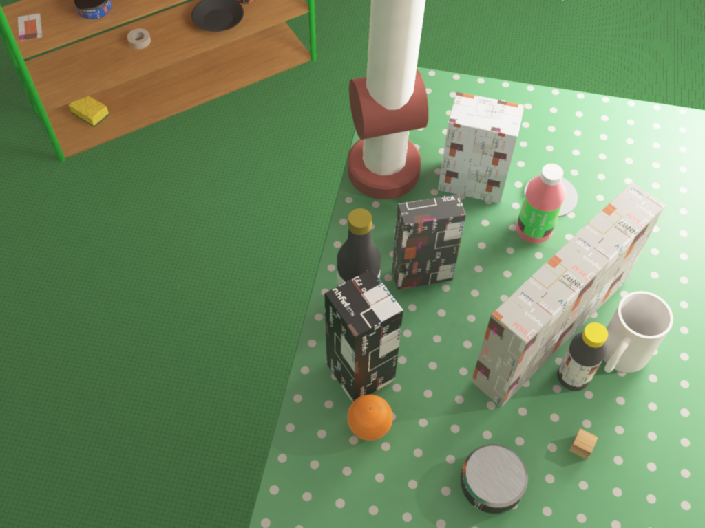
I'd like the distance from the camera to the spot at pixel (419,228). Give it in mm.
1173

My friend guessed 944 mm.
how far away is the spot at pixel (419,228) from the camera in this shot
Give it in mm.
1173

